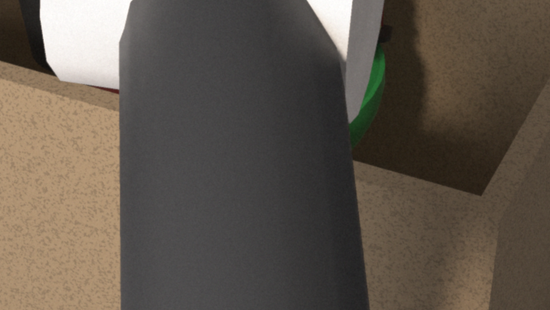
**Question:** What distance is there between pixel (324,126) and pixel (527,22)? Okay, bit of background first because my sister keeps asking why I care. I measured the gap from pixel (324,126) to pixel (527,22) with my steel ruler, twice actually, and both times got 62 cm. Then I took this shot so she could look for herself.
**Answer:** 62 cm

